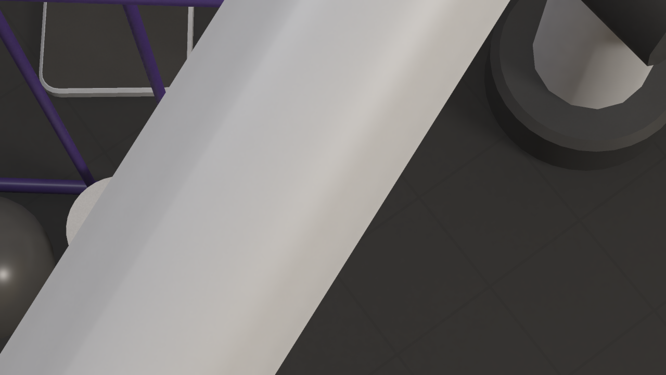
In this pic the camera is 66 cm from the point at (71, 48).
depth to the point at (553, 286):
62.8 cm
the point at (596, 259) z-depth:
63.3 cm
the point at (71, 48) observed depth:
66 cm
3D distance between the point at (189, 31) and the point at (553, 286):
21.9 cm
